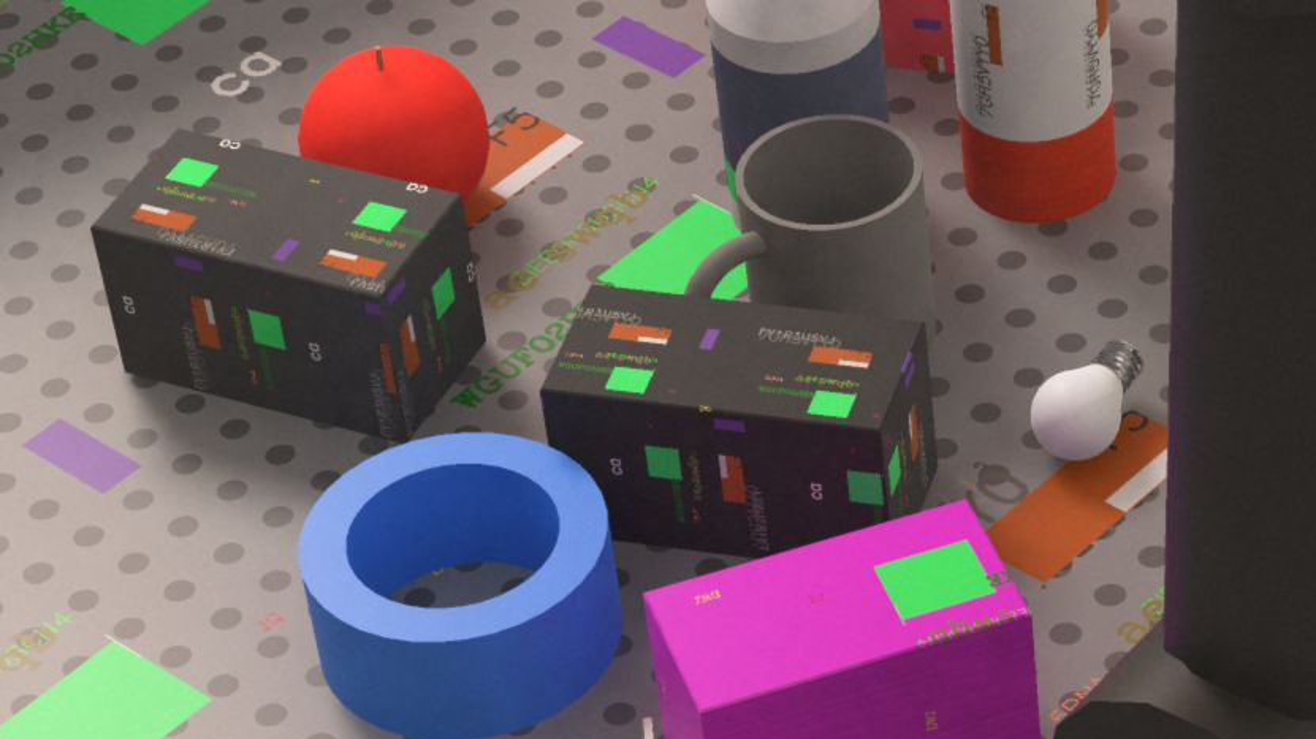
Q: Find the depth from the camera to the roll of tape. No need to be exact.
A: Approximately 1.6 meters.
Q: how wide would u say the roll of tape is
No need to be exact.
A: Approximately 0.1 meters.
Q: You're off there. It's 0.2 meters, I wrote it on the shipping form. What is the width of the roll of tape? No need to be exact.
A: 0.2 meters.
